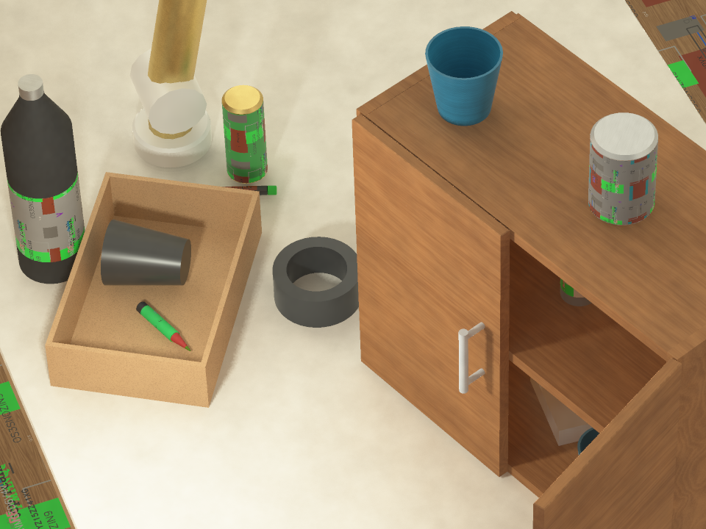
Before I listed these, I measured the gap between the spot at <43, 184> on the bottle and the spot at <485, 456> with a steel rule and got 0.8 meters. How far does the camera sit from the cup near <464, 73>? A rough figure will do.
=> Roughly 5 meters
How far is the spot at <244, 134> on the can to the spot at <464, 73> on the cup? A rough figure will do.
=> Roughly 0.6 meters
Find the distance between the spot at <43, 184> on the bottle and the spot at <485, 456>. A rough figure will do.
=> 0.8 meters
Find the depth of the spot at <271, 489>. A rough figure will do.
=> Roughly 5.2 meters
